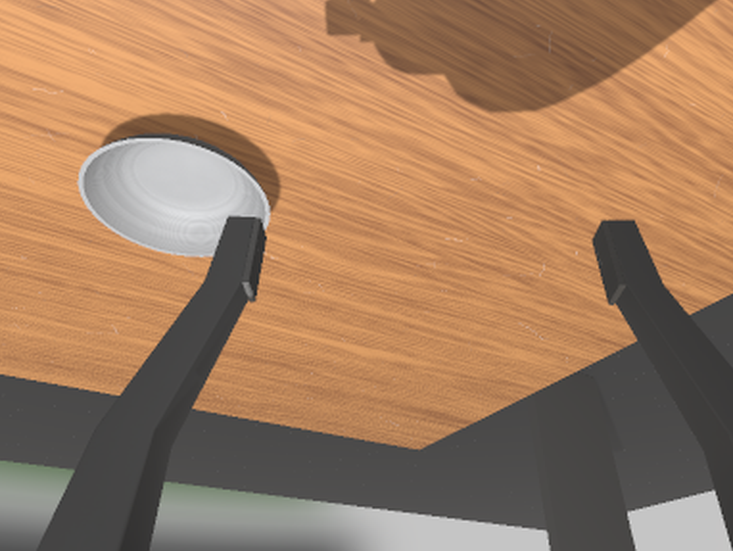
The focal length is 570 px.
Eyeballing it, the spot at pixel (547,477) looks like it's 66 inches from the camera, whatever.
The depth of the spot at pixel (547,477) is 90 inches.
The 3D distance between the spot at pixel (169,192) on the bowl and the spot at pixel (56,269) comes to 6 inches.
